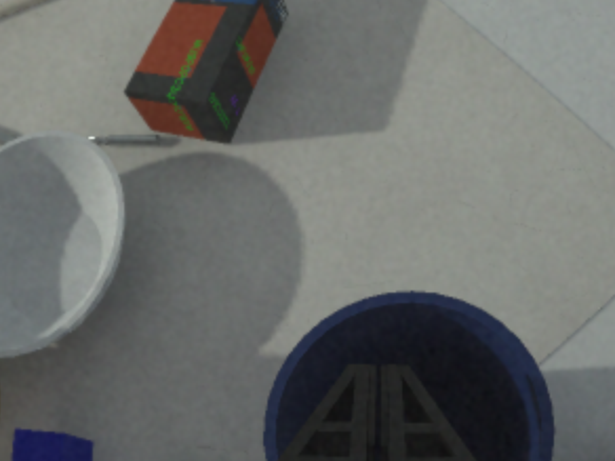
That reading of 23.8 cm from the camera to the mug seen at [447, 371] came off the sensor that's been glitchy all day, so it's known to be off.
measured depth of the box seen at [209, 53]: 29.7 cm.
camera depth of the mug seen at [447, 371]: 22.9 cm.
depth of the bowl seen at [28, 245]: 31.5 cm.
